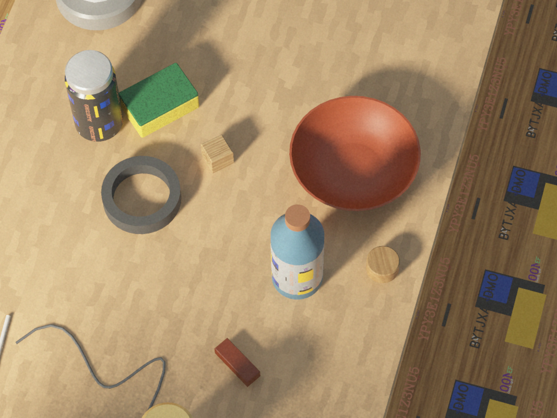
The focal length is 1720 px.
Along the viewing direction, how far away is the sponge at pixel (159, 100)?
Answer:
The sponge at pixel (159, 100) has a depth from the camera of 229 cm.
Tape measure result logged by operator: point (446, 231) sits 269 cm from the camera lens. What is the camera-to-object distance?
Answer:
The camera sees point (446, 231) at a depth of 269 cm.
